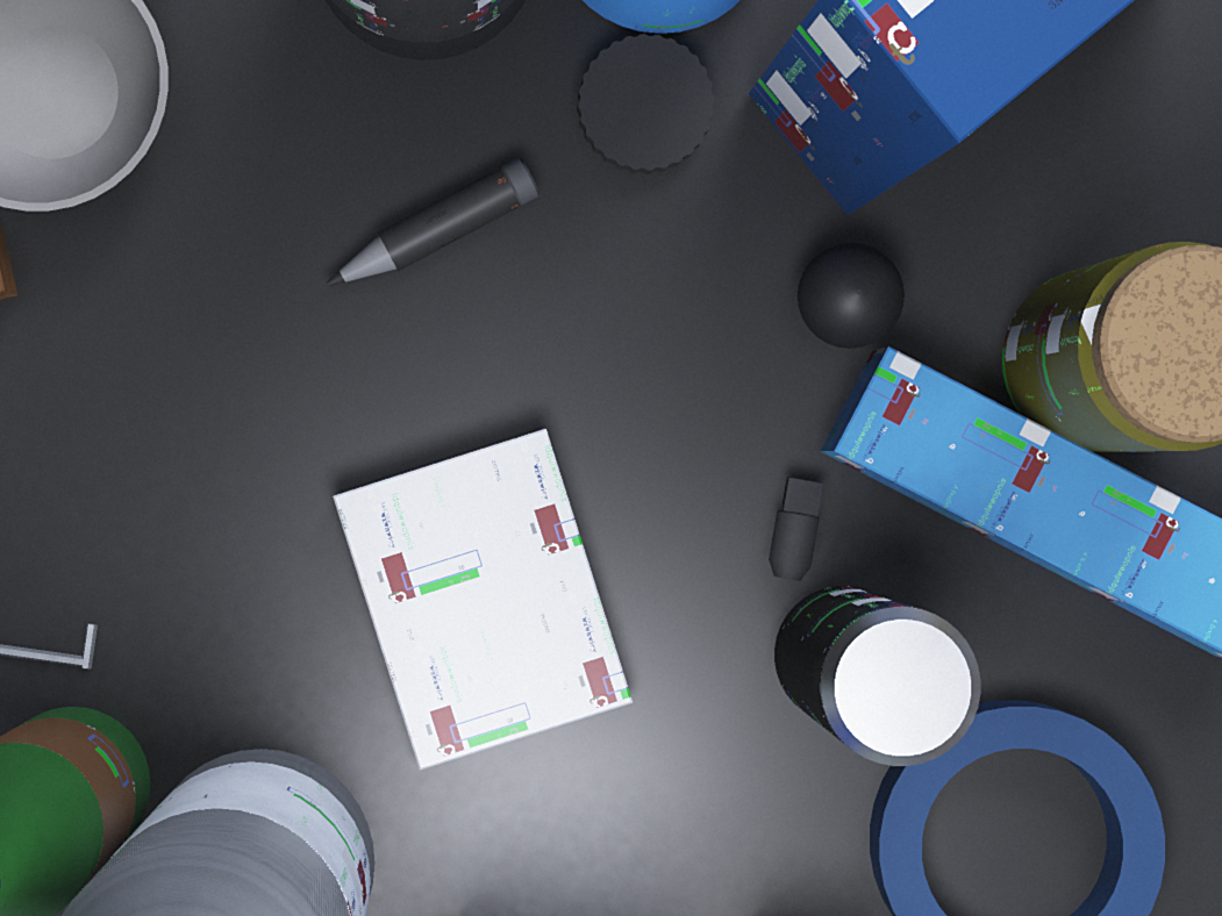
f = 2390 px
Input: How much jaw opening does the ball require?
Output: Approx. 3.9 centimeters
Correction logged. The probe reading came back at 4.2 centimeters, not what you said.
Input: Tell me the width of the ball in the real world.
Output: 4.2 centimeters
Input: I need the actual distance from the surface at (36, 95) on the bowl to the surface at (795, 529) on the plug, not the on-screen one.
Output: Approx. 36.1 centimeters
